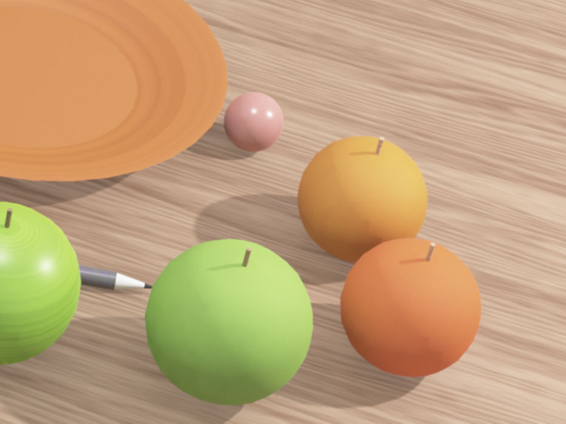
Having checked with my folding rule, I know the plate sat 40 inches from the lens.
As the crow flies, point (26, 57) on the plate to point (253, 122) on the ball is 5.5 inches.
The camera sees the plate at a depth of 40 inches.
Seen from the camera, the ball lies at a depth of 38.3 inches.
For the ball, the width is 1.3 inches.
